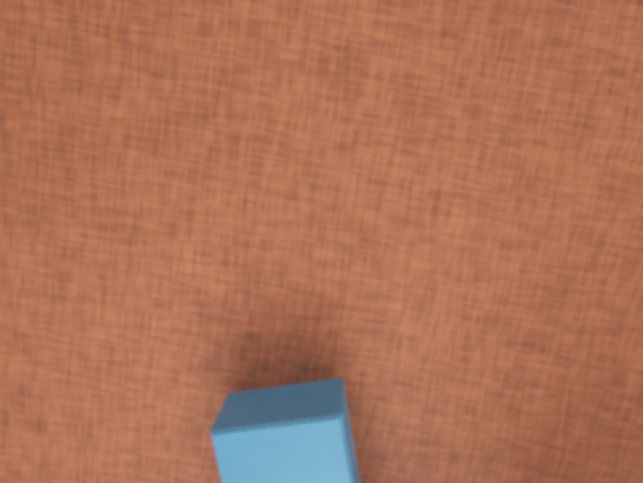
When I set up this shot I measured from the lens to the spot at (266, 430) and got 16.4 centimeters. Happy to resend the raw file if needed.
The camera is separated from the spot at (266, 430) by 16.4 centimeters.
